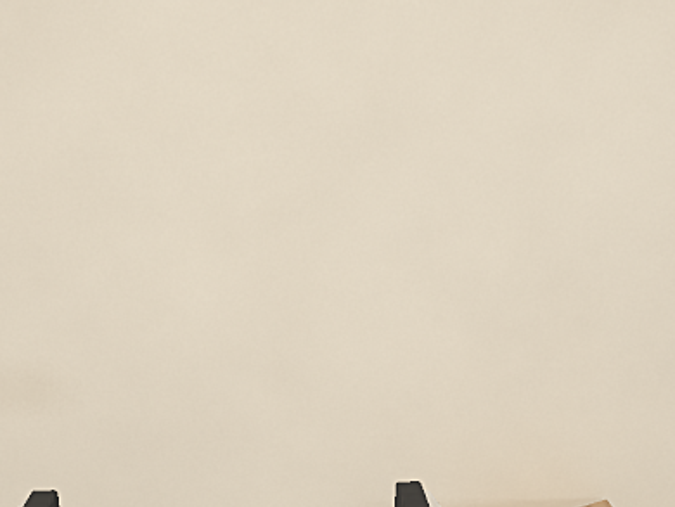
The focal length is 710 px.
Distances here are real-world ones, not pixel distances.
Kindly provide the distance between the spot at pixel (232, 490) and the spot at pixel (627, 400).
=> 0.112 metres
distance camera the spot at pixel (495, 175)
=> 0.182 metres
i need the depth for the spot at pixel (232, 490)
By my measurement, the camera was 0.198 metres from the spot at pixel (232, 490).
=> 0.198 metres
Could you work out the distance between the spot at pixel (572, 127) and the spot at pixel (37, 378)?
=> 0.153 metres
